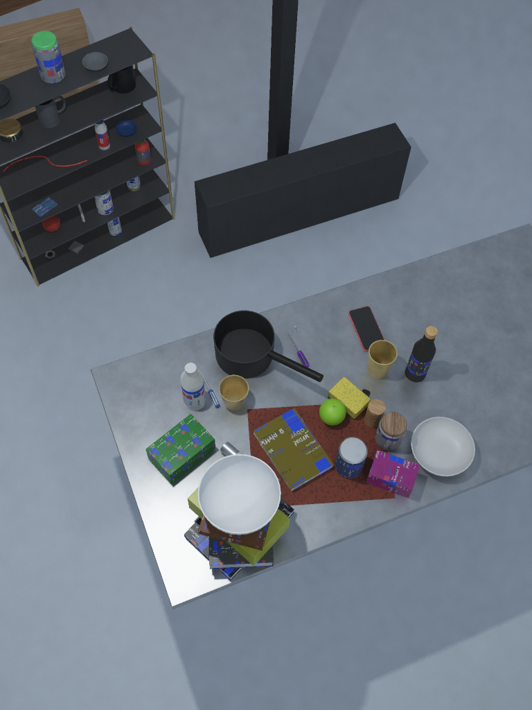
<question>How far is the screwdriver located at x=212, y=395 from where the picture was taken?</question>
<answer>2.24 meters.</answer>
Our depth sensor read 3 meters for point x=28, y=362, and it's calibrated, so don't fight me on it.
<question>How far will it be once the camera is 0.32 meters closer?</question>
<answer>2.68 meters.</answer>
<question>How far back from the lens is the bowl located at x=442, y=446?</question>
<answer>2.07 meters.</answer>
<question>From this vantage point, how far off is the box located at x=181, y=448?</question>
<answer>1.99 meters.</answer>
